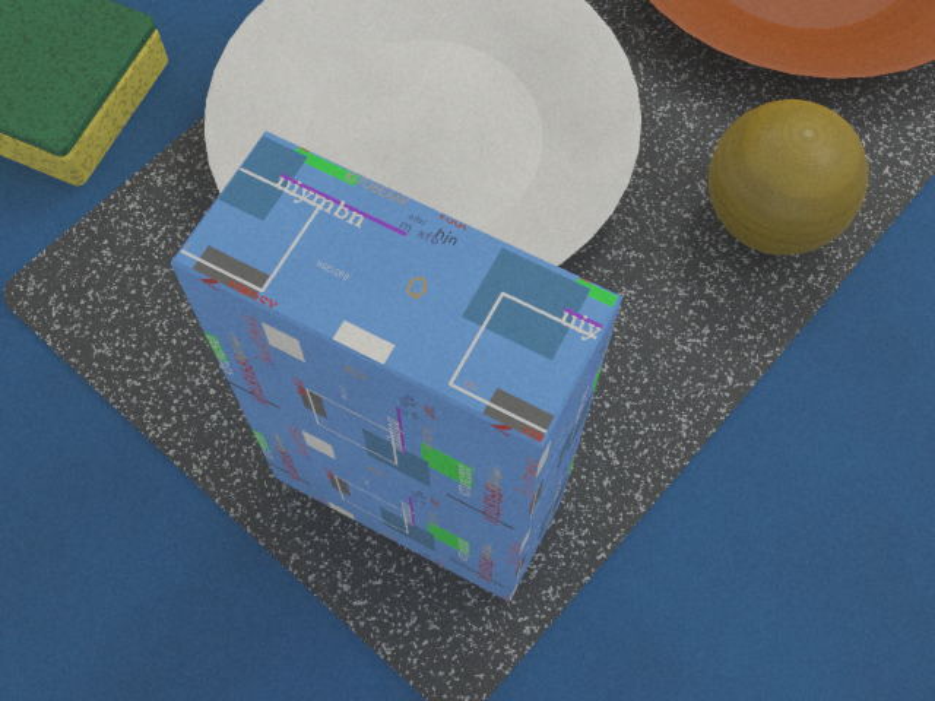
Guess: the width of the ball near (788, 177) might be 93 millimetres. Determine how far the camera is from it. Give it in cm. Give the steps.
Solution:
Actual span ≈ 5.4 cm
Endpoints: (709, 177), (867, 177)
Span in the image = 867 − 709 = 158 px
Focal length ≈ 1130 px
Depth = focal length × actual span / span in the image = 1130 × 5.4 / 158 = 38.6 cm
